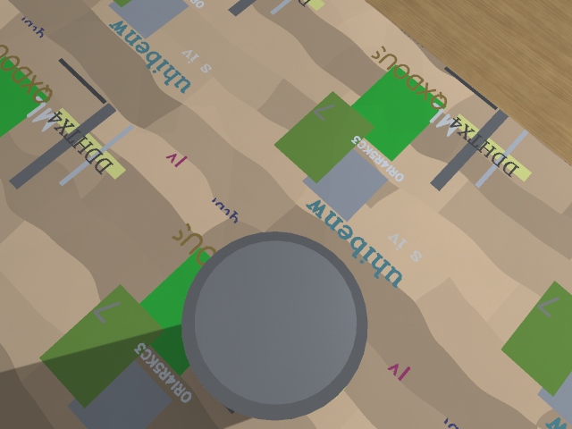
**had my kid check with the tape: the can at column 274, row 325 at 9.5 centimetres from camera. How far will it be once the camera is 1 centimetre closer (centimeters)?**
8.5 centimetres.

